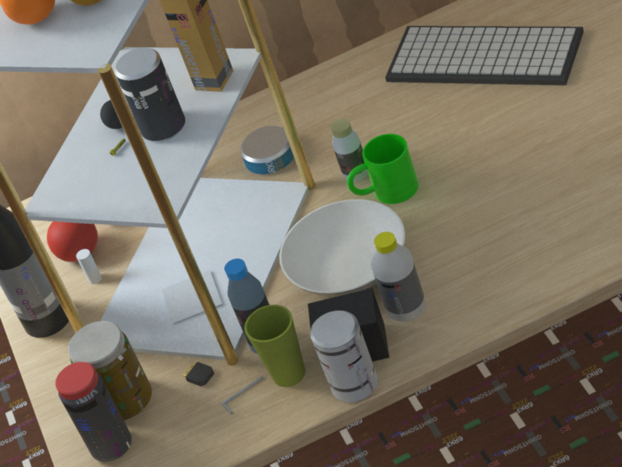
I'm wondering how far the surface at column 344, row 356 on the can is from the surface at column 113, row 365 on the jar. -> around 1.1 feet
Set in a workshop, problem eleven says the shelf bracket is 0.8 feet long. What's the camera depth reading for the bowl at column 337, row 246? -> around 8.5 feet
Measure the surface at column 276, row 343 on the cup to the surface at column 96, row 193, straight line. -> around 1.1 feet
